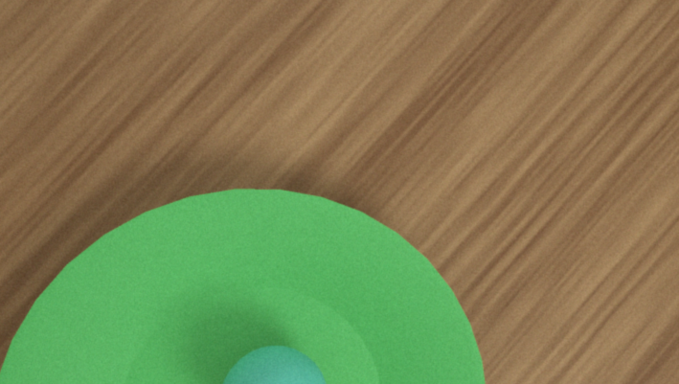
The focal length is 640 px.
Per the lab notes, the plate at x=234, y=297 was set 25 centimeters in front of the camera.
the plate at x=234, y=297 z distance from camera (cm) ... 25
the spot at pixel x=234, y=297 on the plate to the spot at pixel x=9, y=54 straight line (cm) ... 12
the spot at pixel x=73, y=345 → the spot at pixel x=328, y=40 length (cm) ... 15
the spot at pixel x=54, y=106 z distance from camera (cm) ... 24
